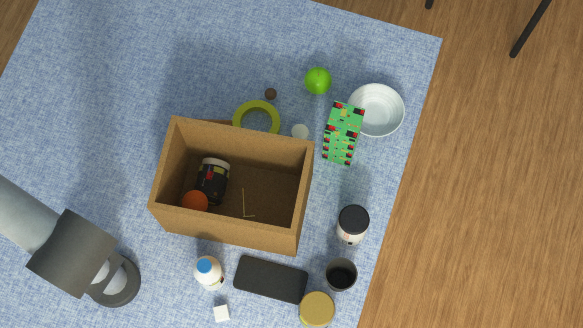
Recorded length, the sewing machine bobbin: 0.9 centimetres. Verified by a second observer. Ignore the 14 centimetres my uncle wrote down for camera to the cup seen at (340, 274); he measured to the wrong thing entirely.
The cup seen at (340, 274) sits 158.6 centimetres from the camera.
